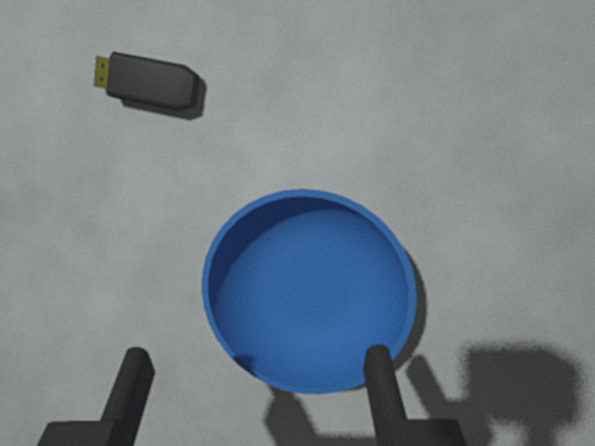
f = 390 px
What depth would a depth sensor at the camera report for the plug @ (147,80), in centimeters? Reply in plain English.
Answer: Depth: 17.7 centimetres.
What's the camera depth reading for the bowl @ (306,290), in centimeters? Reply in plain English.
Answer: Around 18.8 centimetres.
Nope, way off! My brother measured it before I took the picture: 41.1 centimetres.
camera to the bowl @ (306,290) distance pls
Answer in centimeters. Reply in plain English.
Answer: That's 41.1 centimetres.
